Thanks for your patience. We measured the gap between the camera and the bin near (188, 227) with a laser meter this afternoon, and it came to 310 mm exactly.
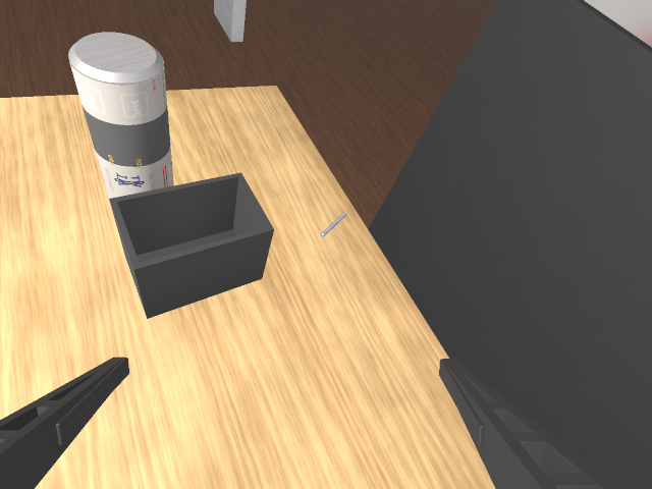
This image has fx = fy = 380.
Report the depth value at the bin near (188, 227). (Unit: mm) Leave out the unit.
310

